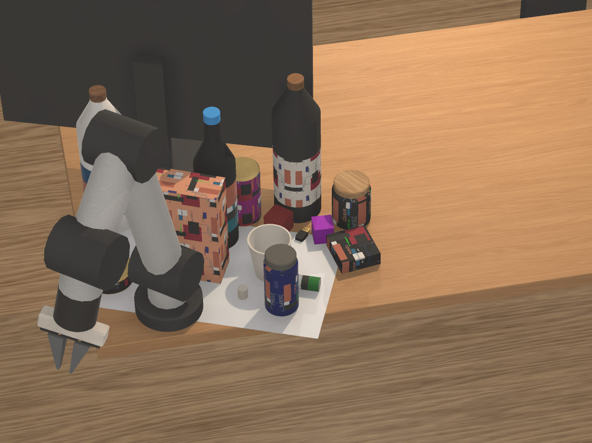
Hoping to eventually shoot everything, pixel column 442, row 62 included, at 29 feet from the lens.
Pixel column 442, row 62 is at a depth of 14 feet.
